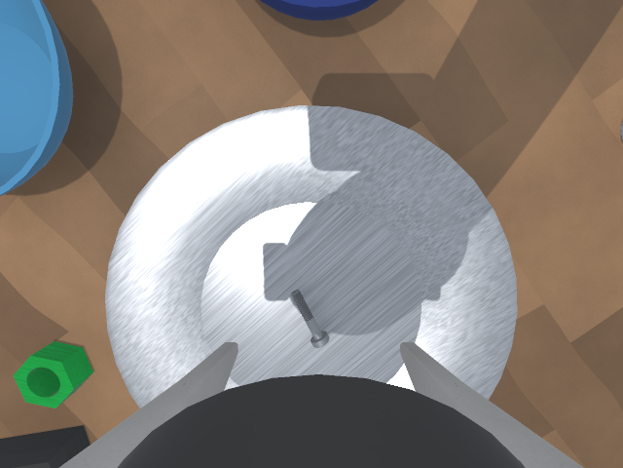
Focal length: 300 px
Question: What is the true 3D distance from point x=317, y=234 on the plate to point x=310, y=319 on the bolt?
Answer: Measured in 3D, the distance from point x=317, y=234 on the plate to point x=310, y=319 on the bolt is 5.1 centimeters.

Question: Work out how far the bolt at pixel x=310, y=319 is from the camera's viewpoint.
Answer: The distance from the camera to the bolt at pixel x=310, y=319 is 17.9 centimeters.

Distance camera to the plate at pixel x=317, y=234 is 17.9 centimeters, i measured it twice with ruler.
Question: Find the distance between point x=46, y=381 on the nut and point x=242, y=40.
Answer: Measured in 3D, the distance from point x=46, y=381 on the nut to point x=242, y=40 is 24.4 centimeters.

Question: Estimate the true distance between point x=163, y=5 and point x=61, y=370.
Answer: From point x=163, y=5 to point x=61, y=370 it is 22 centimeters.

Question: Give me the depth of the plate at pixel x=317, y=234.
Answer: The plate at pixel x=317, y=234 has a depth from the camera of 17.9 centimeters.

